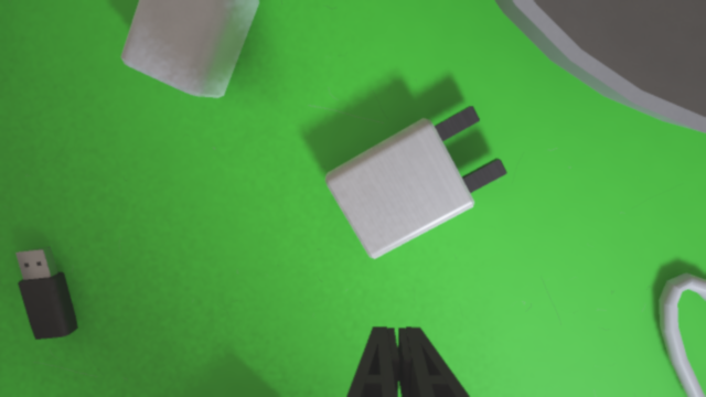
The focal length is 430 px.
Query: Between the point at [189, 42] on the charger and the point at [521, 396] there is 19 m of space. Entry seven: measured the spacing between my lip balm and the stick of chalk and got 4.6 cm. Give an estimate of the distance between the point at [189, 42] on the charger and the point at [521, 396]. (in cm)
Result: 19 m can't be right. It looks like about 19 cm.
